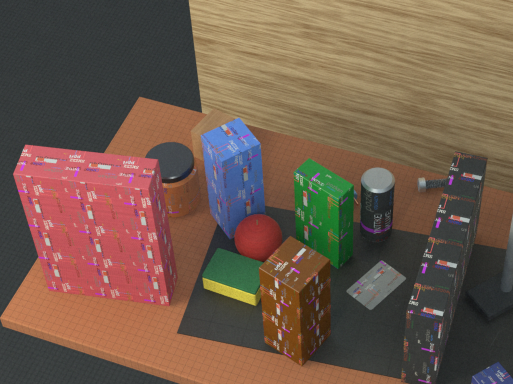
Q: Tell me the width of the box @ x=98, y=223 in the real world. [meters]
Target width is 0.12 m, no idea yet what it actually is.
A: roughly 0.22 m
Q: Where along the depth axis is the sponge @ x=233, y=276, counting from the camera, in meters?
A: roughly 1.94 m
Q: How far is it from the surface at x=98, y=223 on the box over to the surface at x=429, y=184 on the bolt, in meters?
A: roughly 0.59 m
